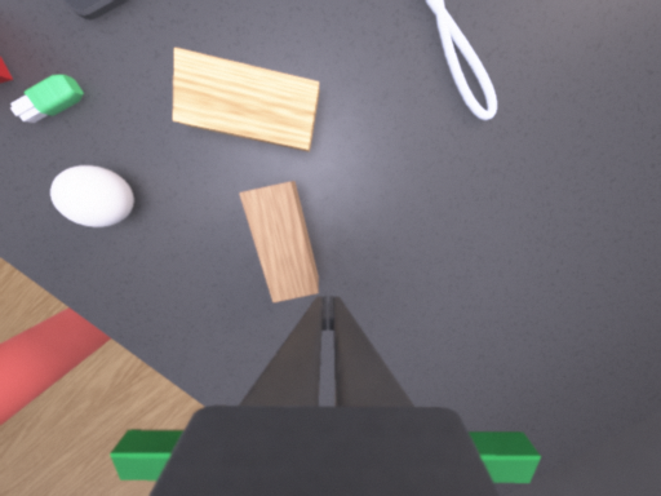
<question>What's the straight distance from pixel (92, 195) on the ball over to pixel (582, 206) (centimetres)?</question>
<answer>38.1 cm</answer>
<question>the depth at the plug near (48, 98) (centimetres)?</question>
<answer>16.8 cm</answer>
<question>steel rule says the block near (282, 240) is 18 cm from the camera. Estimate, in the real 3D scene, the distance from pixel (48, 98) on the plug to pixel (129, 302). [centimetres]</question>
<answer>15.9 cm</answer>
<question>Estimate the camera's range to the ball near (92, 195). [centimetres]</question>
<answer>15.9 cm</answer>
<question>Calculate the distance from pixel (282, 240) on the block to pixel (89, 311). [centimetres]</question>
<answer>19.6 cm</answer>
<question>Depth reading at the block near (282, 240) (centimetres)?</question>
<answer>18 cm</answer>
